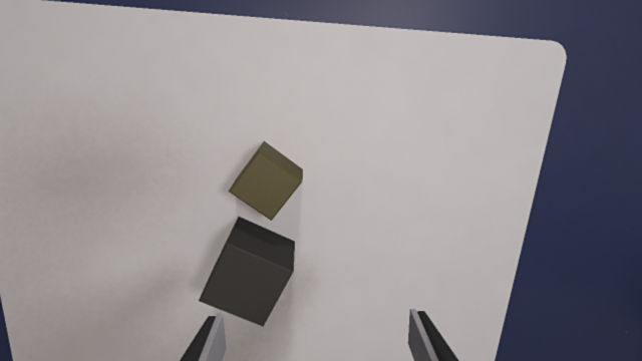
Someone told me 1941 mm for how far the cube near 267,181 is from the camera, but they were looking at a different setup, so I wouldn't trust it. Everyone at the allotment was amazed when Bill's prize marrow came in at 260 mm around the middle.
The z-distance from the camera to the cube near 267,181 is 194 mm.
